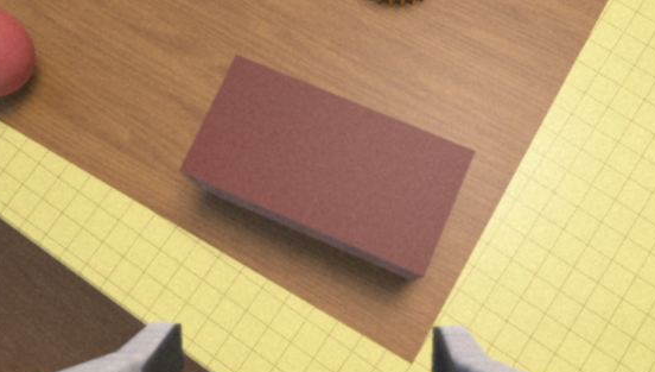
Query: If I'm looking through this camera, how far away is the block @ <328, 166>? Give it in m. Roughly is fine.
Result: 0.23 meters.
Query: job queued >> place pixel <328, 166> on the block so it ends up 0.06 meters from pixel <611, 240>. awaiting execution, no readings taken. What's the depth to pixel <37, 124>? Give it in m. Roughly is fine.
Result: 0.29 meters.
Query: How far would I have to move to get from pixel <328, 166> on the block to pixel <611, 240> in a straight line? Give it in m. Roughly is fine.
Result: 0.14 meters.
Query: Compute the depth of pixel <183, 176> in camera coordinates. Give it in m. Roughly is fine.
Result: 0.28 meters.
